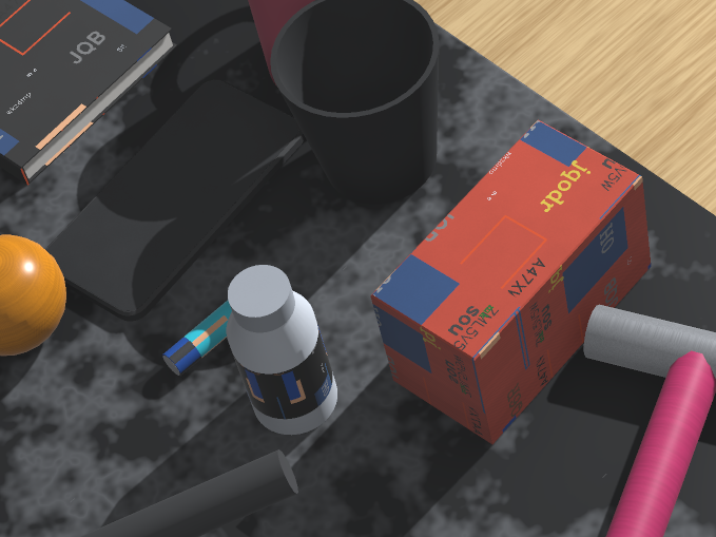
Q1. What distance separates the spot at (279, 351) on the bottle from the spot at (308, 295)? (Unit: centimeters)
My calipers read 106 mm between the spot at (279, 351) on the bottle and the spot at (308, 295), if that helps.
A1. 10.6 centimeters.

